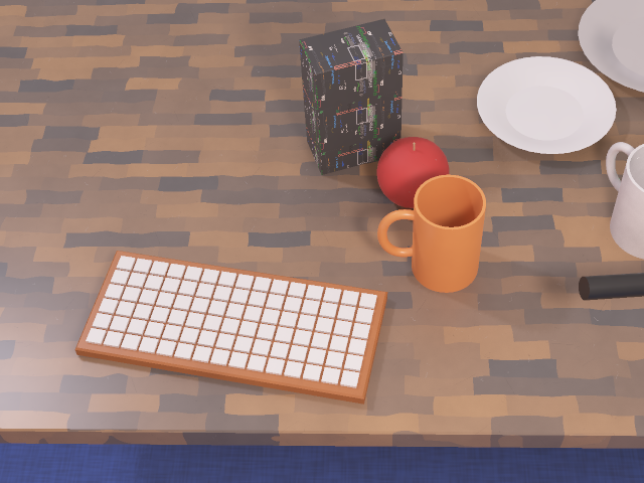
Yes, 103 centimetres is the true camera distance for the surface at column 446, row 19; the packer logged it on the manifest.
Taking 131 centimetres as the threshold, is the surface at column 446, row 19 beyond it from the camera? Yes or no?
no
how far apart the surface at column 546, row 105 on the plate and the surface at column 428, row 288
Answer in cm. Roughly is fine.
Straight line: 23 centimetres.
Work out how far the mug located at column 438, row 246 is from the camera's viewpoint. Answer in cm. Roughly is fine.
That's 79 centimetres.
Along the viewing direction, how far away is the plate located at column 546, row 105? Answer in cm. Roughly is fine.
That's 95 centimetres.
